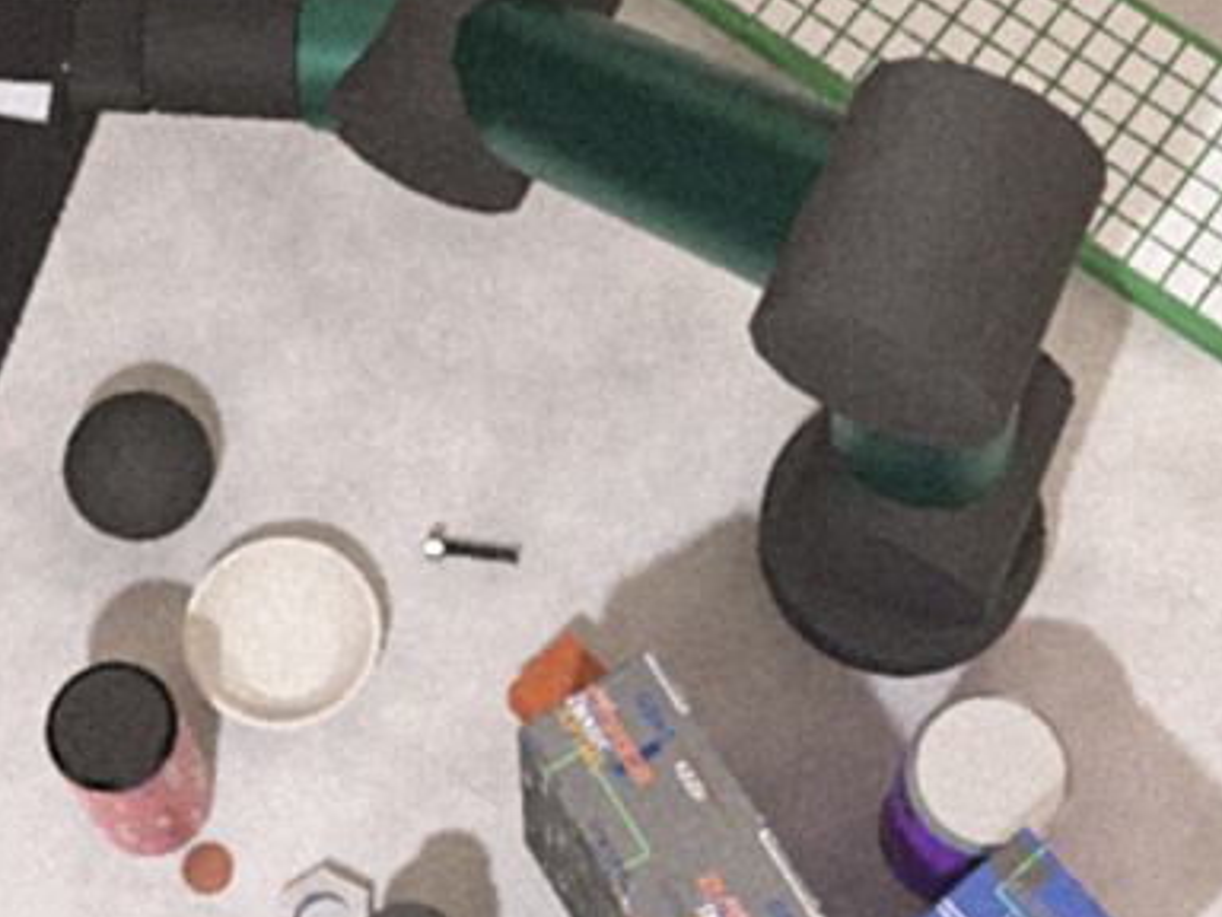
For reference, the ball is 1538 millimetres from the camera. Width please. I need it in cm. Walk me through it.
Distance from the camera = 153.8 cm (your figure)
Endpoints: (65, 466), (211, 466)
Apparent size = 211 - 65 = 146 px
Focal length ~ 3000 px
True size = distance from the camera * apparent size / focal length = 153.8 * 146 / 3000 = 7.5 cm
